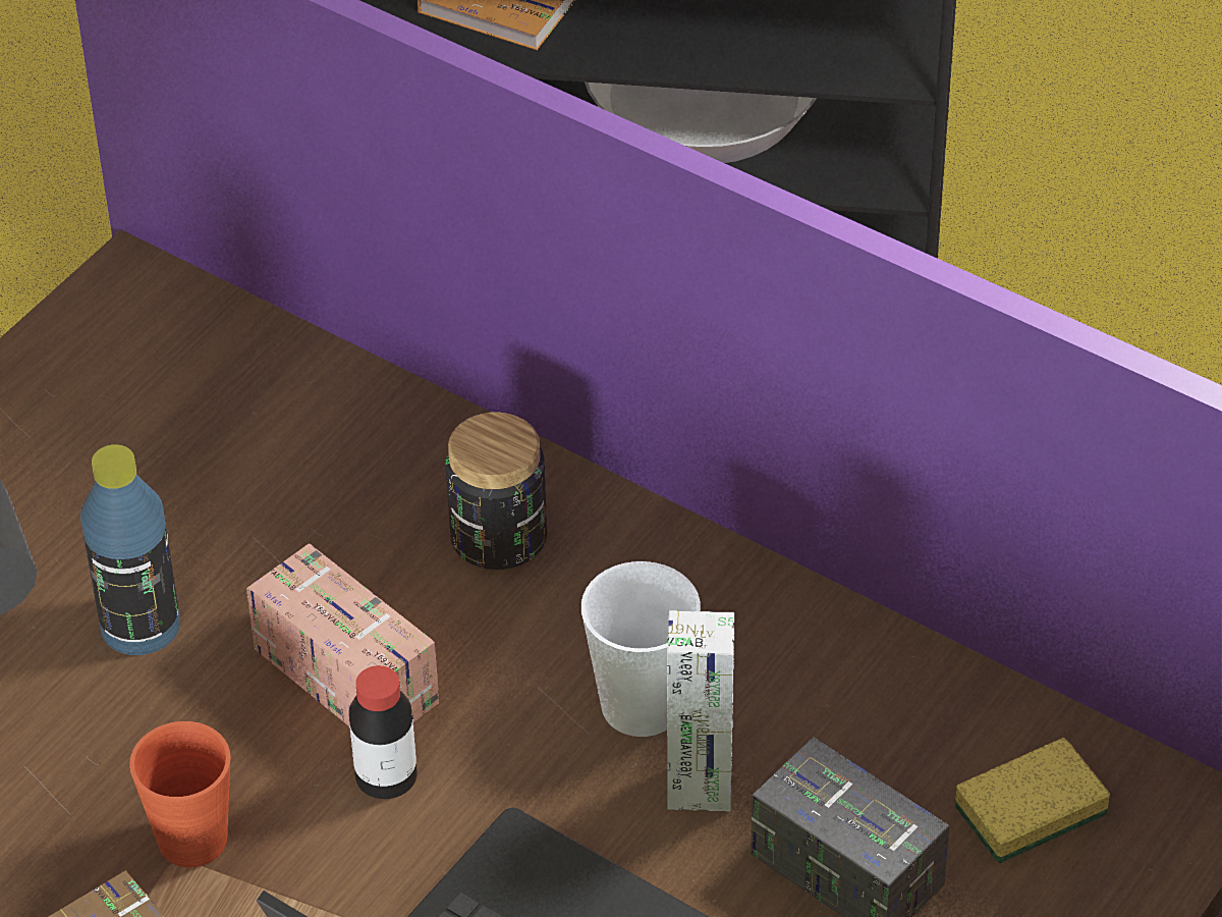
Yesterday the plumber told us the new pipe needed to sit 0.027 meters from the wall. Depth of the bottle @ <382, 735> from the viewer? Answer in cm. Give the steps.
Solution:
Physical size ≈ 4.2 cm
Edge pixels: (351, 735), (412, 729)
Size in the image = sqrt((412 - 351)^2 + (735 - 729)^2) = 61 px
Focal length ≈ 3630 px
Distance from the camera = focal length * physical size / size in the image = 3630 * 4.2 / 61 = 249.9 cm
